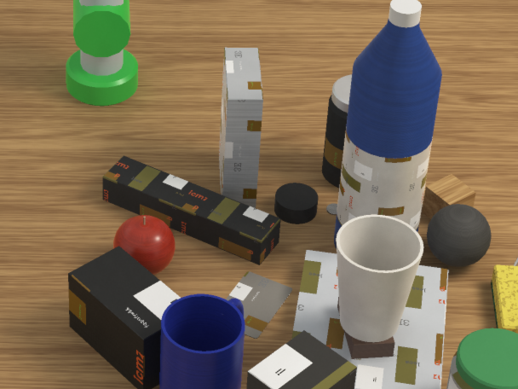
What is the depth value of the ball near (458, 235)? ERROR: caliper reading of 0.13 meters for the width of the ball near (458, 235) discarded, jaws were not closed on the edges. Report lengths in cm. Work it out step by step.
Actual size ~ 6.5 cm
Edges: (436, 212), (481, 257)
Size in the image = sqrt((481 - 436)**2 + (257 - 212)**2) = 64 px
Focal length ~ 1620 px
Depth = focal length * actual size / size in the image = 1620 * 6.5 / 64 = 164.5 cm
